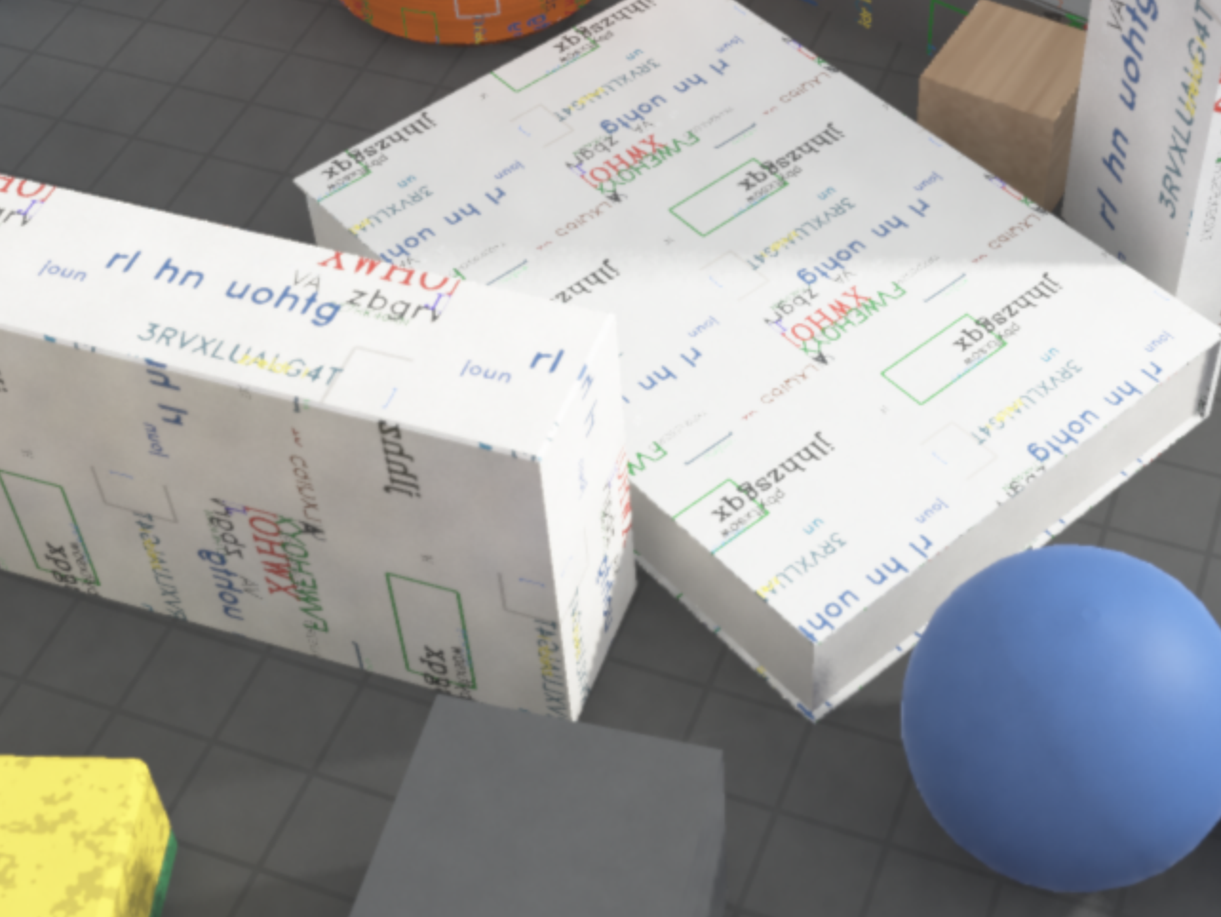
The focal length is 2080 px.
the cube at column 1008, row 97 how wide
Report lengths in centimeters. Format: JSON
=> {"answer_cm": 4.1}
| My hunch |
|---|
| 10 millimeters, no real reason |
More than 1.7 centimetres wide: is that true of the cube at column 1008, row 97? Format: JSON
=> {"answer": true}
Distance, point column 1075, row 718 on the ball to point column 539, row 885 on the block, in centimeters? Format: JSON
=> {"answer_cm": 10}
